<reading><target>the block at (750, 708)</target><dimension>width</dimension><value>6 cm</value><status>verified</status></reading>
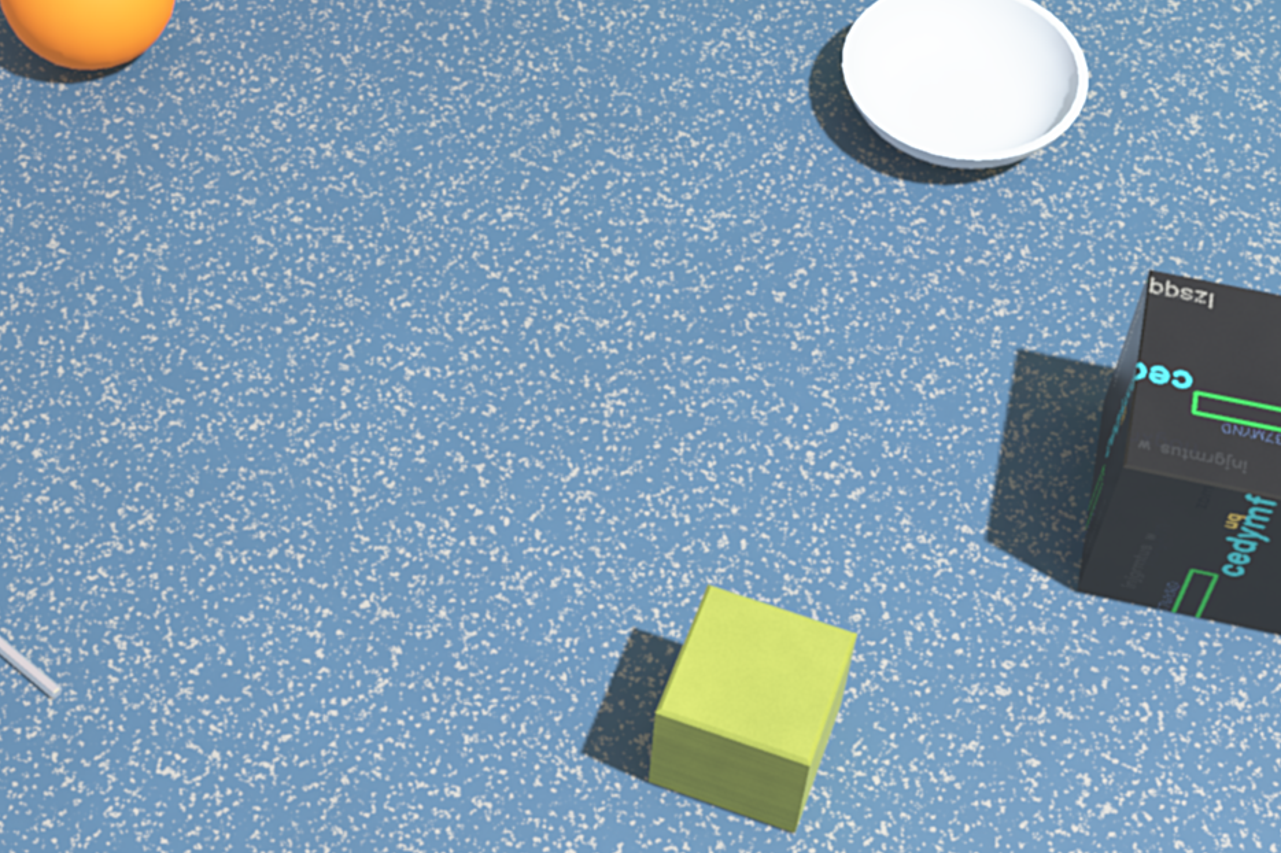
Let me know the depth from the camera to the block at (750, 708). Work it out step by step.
Real size = 6.0 cm, as given
Edges: (669, 678), (830, 734)
Size in pixels = √((830 − 669)² + (734 − 678)²) = 170 px
Focal length ≈ 2360 px
Distance = focal length × real size ÷ size in pixels = 2360 × 6.0 ÷ 170 = 83.3 cm
